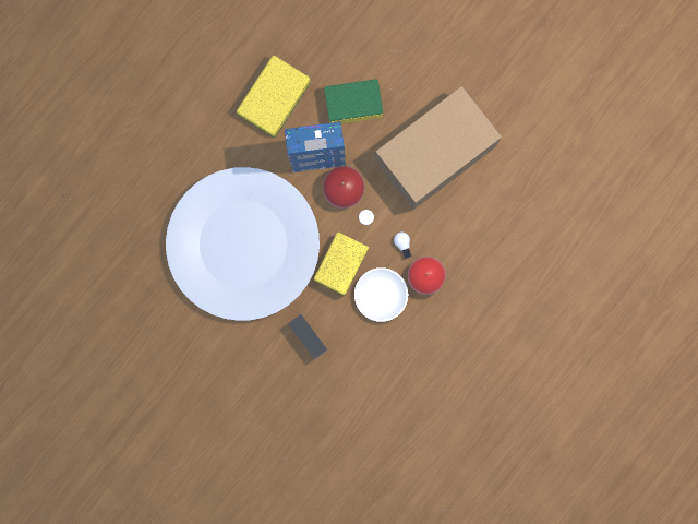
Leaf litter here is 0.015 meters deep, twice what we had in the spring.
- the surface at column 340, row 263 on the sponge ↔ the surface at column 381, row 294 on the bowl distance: 0.09 meters.
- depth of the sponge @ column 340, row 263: 2.07 meters.
